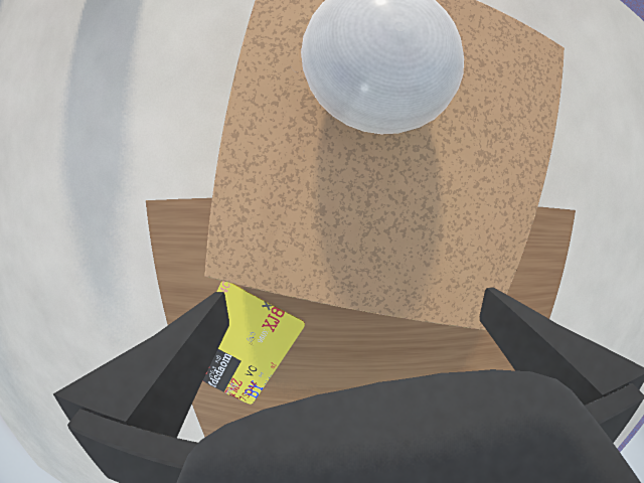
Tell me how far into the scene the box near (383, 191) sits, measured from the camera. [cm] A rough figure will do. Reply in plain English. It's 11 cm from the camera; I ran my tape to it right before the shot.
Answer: The box near (383, 191) is at a depth of 11 cm.
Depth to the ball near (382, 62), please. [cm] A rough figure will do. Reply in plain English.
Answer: The ball near (382, 62) sits 6 cm from the camera.
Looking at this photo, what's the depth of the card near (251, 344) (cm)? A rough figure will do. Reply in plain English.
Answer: Measured from the camera, the card near (251, 344) is 19 cm away.
